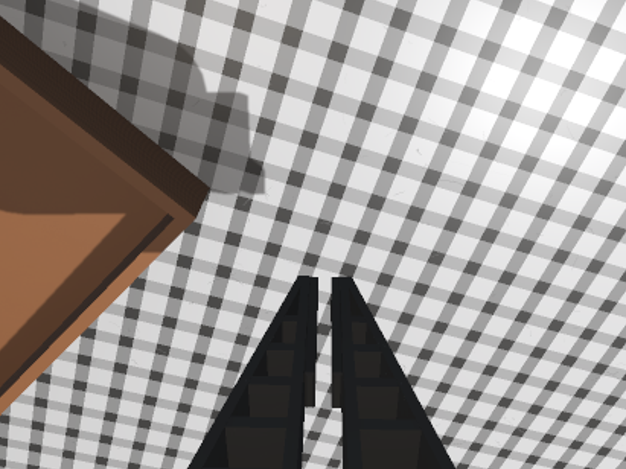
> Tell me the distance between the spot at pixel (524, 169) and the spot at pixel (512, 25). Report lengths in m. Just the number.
0.049
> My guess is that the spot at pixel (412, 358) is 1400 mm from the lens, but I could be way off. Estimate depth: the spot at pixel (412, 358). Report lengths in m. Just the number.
0.212
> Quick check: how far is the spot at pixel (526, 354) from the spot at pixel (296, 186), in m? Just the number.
0.121
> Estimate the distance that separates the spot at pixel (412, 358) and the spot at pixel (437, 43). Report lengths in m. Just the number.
0.126
